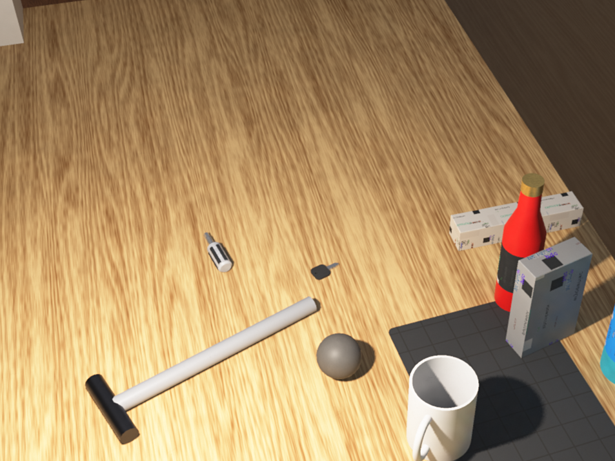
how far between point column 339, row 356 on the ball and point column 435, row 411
~0.184 metres.
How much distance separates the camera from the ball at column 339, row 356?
~1.303 metres.
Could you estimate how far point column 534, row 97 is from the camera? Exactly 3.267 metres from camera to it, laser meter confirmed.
3.267 metres.
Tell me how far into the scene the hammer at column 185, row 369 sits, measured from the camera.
~1.339 metres.
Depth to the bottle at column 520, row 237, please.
~1.324 metres.
